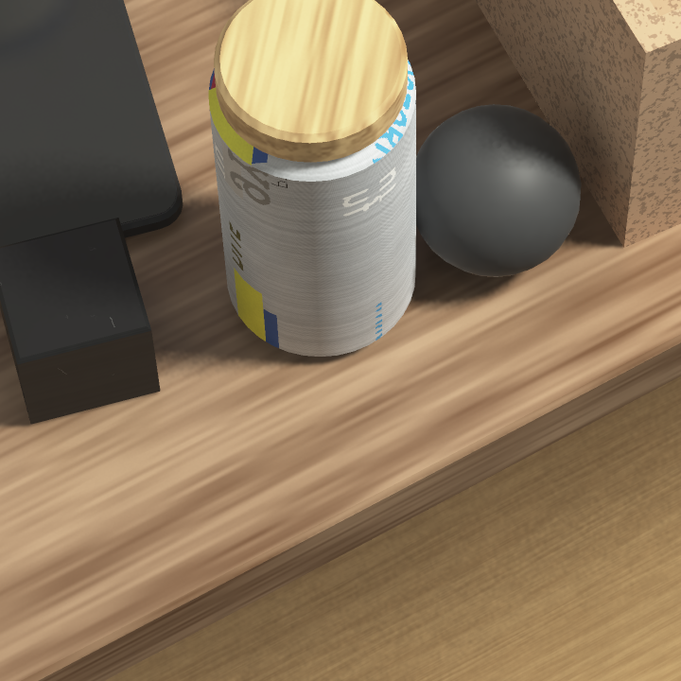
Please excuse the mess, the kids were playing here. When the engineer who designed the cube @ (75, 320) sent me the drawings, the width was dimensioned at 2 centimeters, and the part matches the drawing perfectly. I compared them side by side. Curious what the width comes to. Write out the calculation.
Real size = 2.0 cm, as given
There's nothing to calculate: the width is 2.0 cm.
